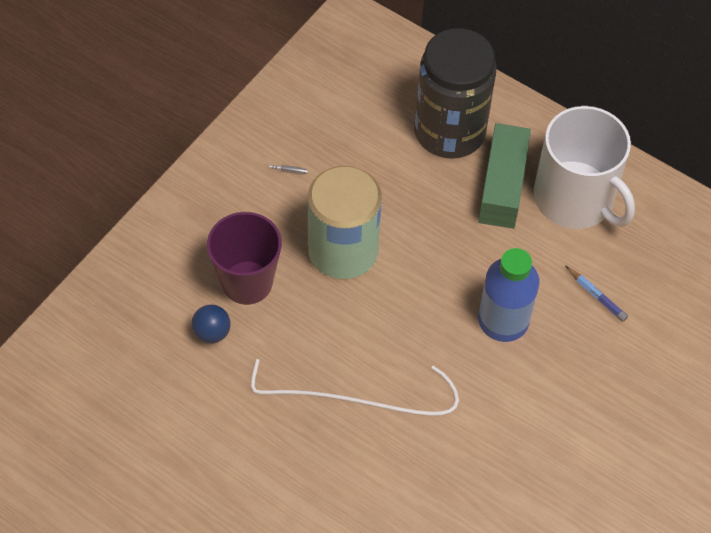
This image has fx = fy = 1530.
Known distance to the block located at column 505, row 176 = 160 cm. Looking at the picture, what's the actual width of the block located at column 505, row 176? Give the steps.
Distance = 160.0 cm (your figure)
Edges: (487, 173), (522, 178)
Size in the image = √((522 - 487)² + (178 - 173)²) = 35 px
Real size = distance × size in the image / focal length = 160.0 × 35 / 1530 = 3.7 cm
